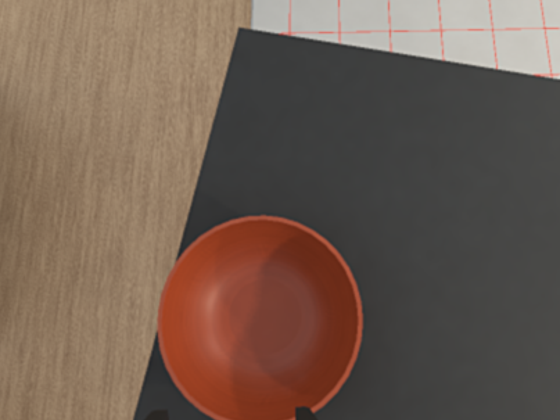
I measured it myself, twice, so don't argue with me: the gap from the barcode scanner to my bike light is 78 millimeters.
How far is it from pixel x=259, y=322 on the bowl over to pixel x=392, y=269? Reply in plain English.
The 3D distance between pixel x=259, y=322 on the bowl and pixel x=392, y=269 comes to 115 millimeters.
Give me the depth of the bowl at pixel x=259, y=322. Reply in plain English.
The camera sees the bowl at pixel x=259, y=322 at a depth of 369 millimeters.
